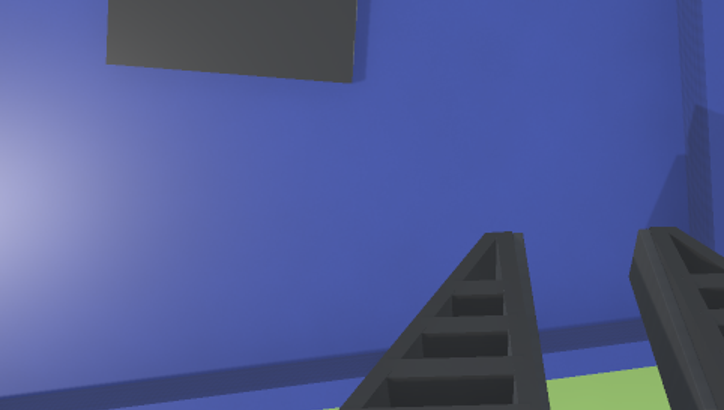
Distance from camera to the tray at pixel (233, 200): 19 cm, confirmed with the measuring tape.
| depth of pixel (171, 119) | 19 cm |
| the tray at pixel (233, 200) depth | 19 cm |
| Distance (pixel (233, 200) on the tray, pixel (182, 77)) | 4 cm |
